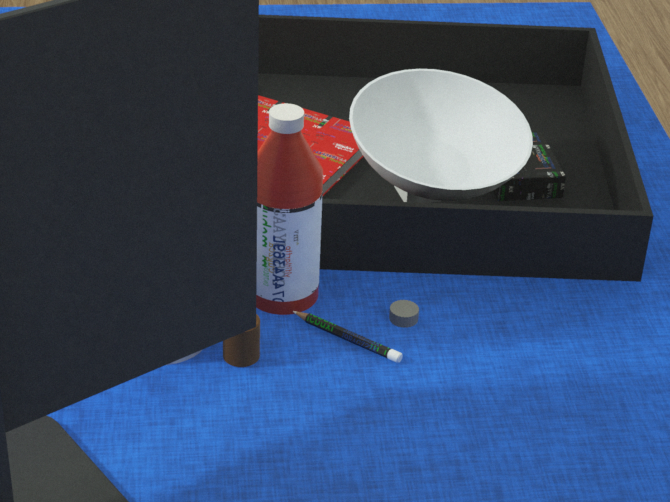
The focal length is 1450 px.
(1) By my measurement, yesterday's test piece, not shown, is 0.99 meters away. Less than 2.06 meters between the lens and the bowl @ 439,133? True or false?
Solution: True.
